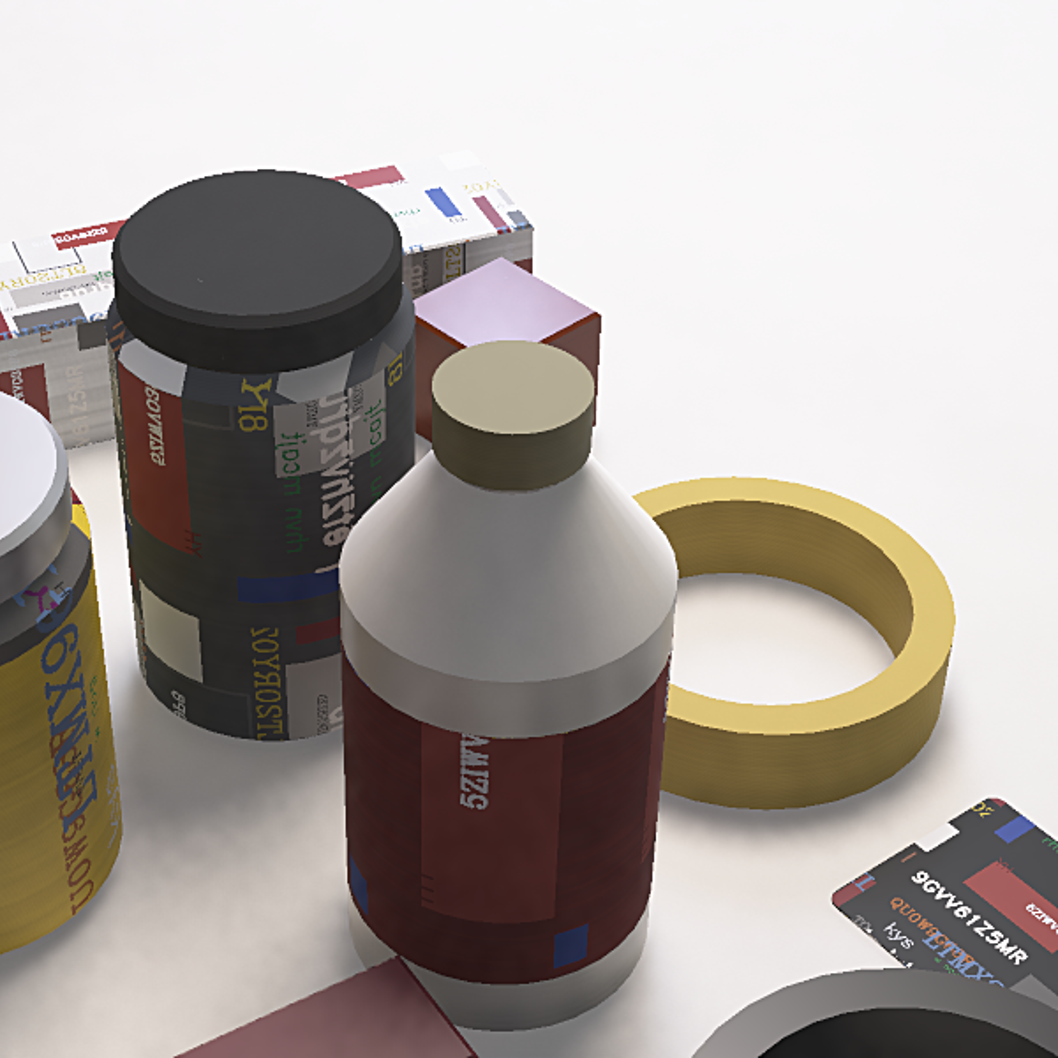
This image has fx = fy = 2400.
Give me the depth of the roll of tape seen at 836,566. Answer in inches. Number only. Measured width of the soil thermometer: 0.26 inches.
23.9
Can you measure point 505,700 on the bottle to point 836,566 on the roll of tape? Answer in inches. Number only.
7.4
